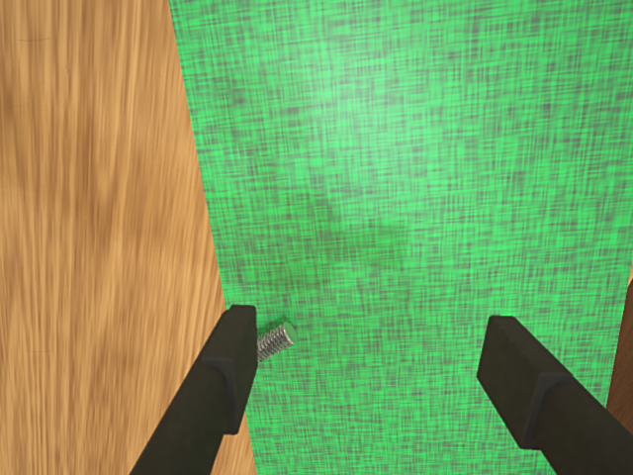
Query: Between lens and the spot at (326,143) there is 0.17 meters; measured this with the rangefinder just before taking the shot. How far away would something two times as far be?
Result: 0.34 meters.
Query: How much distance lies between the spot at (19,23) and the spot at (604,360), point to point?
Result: 0.365 meters.
